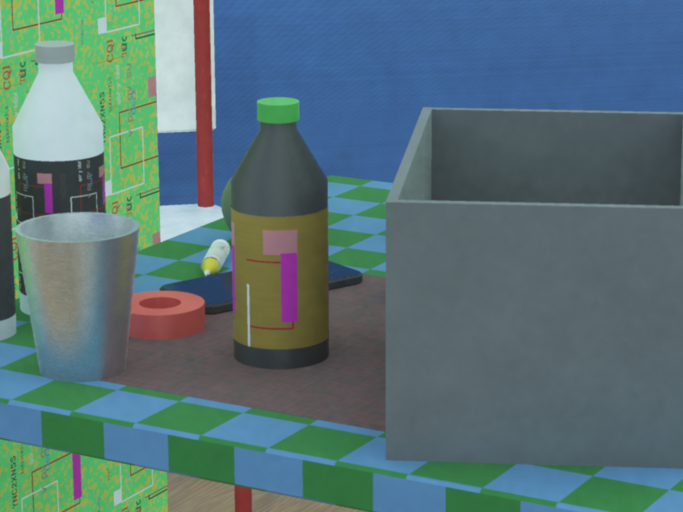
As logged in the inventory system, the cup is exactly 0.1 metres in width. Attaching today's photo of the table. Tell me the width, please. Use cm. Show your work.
True size = 10.0 cm (given)
Answer: 10.0 cm
